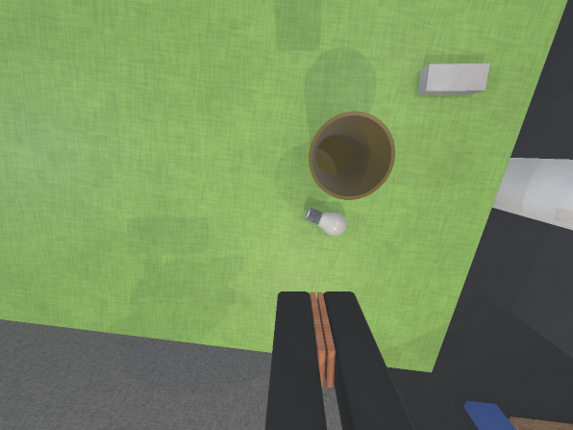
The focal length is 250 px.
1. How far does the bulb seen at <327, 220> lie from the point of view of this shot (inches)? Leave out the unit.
11
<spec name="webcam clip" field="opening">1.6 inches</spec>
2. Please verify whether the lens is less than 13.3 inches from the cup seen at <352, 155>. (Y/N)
Y
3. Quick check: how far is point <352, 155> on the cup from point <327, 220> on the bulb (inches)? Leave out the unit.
3.1
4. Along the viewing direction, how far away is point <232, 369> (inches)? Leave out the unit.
25.8
